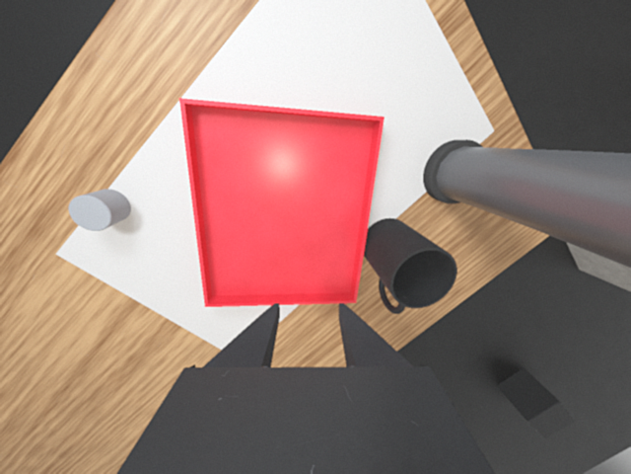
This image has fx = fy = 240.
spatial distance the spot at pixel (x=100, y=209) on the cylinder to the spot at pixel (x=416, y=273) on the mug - 41 centimeters
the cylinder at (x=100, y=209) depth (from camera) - 28 centimeters
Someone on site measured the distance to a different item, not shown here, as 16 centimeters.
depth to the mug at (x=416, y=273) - 35 centimeters
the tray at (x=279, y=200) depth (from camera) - 34 centimeters
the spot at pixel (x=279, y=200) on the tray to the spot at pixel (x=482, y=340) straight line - 189 centimeters
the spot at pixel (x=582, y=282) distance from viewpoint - 154 centimeters
